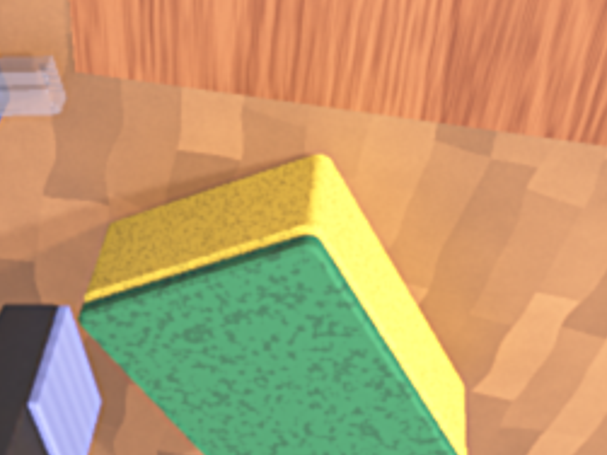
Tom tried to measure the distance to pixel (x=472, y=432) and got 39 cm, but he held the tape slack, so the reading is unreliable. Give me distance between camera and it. 32.7 cm
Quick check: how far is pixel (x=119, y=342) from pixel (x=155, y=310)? 1.6 cm
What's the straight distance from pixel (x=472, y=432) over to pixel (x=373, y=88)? 14 cm
